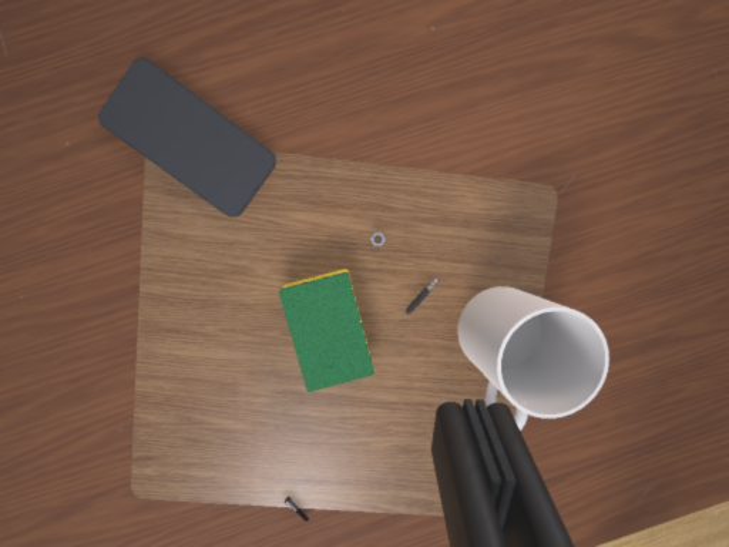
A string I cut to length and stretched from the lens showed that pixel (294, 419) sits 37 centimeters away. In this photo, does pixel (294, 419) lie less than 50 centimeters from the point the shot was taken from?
yes
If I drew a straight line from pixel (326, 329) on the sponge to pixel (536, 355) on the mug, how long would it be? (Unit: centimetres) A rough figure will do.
19 centimeters
